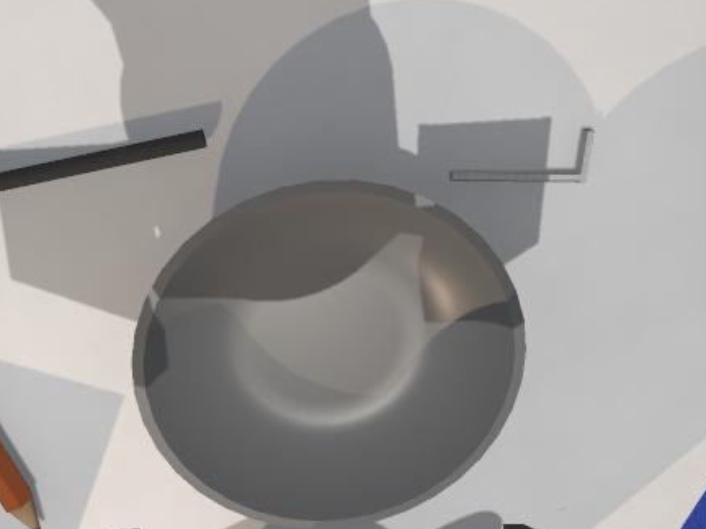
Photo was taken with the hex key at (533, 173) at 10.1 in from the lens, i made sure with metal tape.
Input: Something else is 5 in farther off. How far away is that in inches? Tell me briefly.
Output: That would be 15.1 in.
